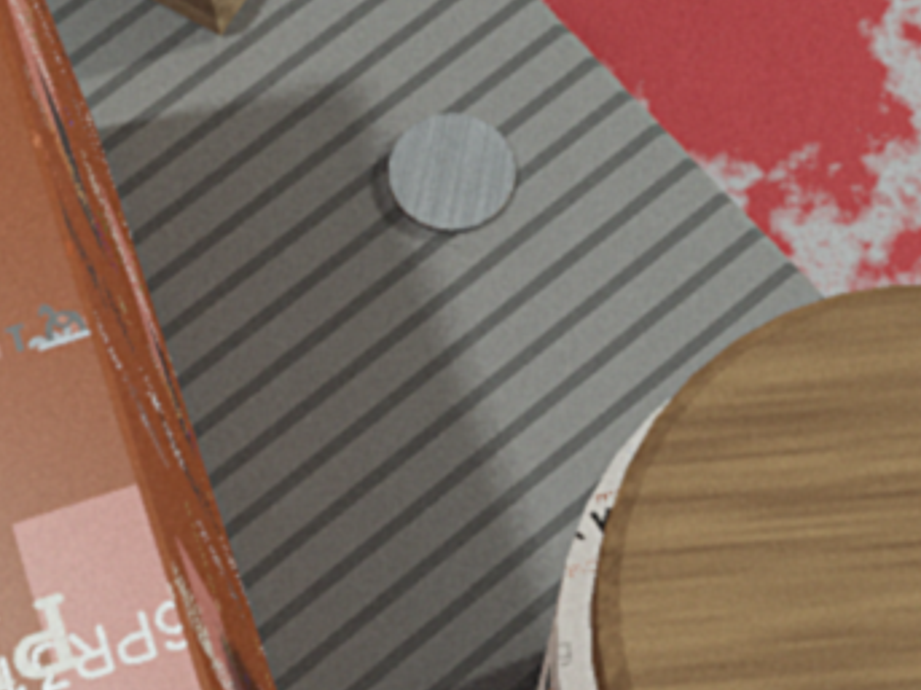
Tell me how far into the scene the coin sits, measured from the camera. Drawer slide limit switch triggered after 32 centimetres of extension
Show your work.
Actual size ≈ 2.2 cm
Endpoints: (390, 173), (514, 173)
Size in pixels = 514 − 390 = 124 px
Focal length ≈ 1940 px
Distance from the camera = focal length × actual size / size in pixels = 1940 × 2.2 / 124 = 34.4 cm
